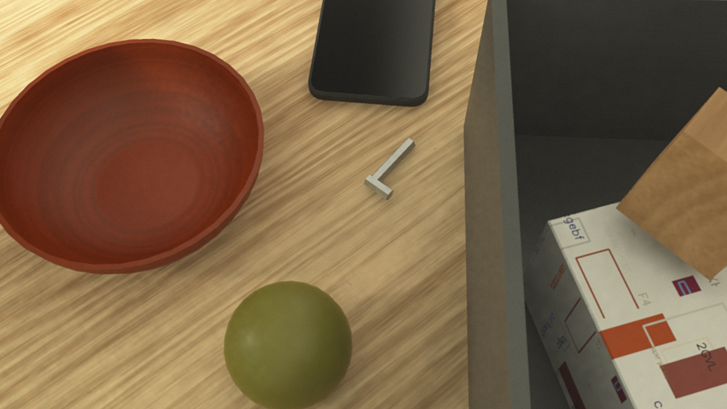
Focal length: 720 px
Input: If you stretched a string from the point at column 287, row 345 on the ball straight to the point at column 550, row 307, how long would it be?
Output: 13.1 centimeters.
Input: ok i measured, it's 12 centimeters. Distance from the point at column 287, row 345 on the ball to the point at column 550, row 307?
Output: 12 centimeters.
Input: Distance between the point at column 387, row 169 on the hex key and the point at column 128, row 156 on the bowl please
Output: 14.5 centimeters.
